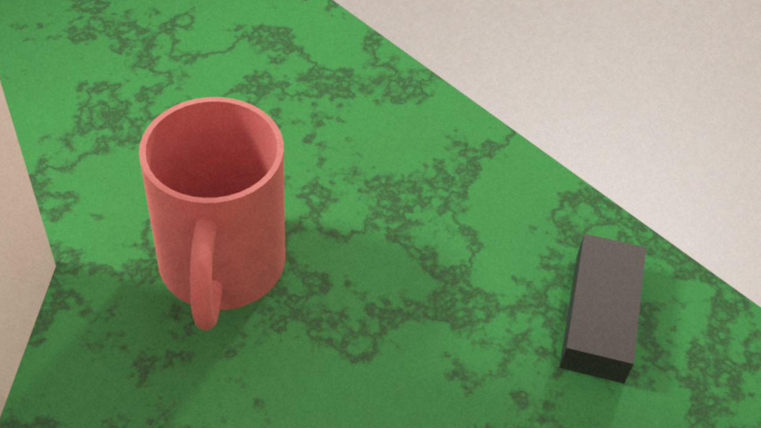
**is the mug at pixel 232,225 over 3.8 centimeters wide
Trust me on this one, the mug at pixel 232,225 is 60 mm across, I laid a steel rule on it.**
yes

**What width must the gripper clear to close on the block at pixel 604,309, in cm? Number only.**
3.2

